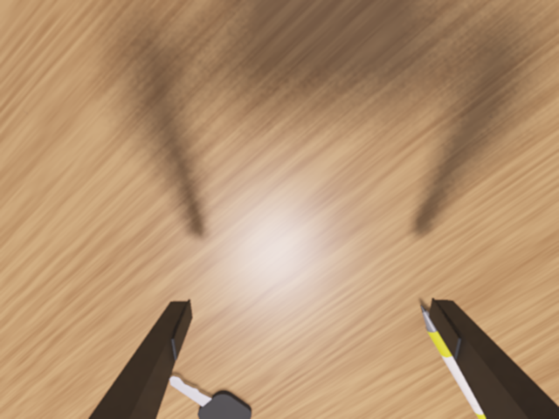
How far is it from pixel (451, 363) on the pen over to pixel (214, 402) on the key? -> Looks like 133mm.
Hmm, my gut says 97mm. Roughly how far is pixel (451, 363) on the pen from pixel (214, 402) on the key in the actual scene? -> It comes to 133mm.
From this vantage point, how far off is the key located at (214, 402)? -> 198mm or so.
